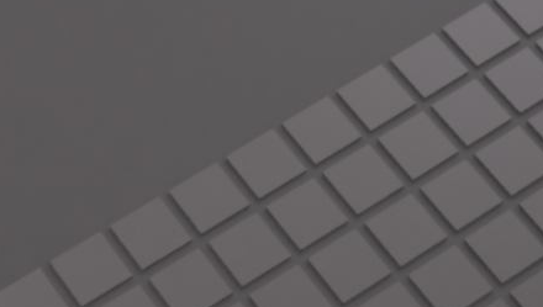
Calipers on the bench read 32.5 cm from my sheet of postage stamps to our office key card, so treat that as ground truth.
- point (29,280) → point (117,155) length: 4.5 cm.
